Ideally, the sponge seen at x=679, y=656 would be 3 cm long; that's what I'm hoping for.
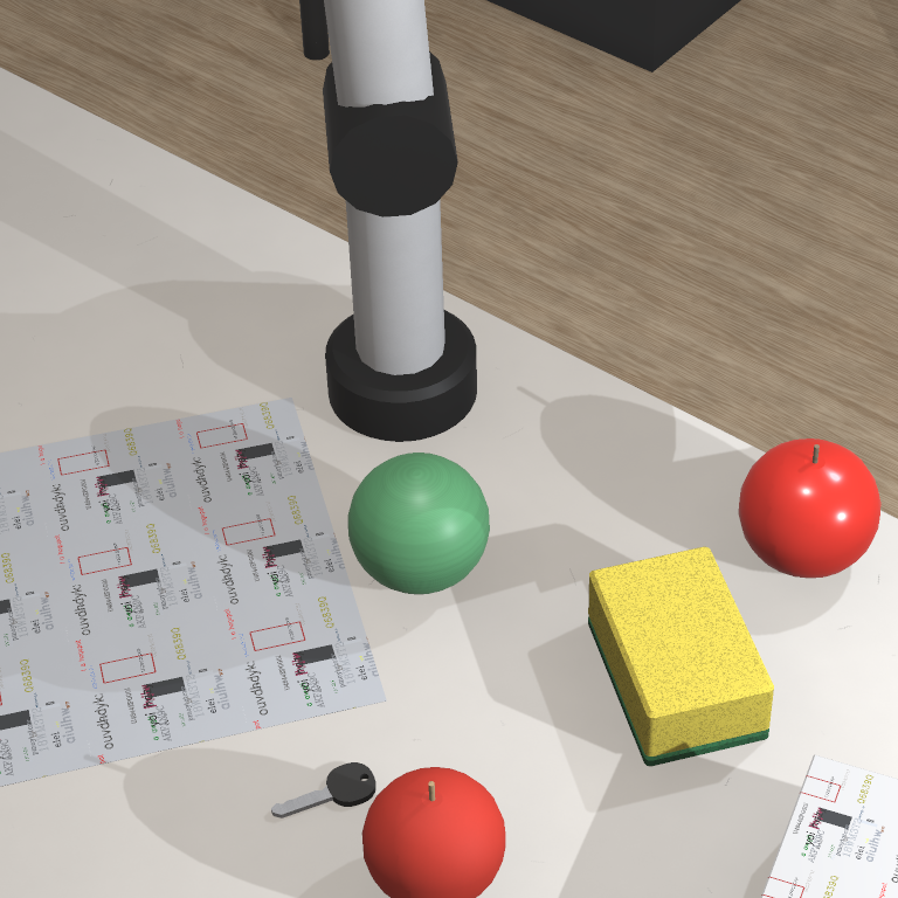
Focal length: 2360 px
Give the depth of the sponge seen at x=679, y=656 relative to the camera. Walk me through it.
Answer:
Actual size: about 9.6 cm
Opposite edges: (642, 560), (719, 750)
Size in the image = sqrt((719 - 642)^2 + (750 - 560)^2) = 205 px
Distance = focal length * actual size / size in the image = 2360 * 9.6 / 205 = 110.5 cm
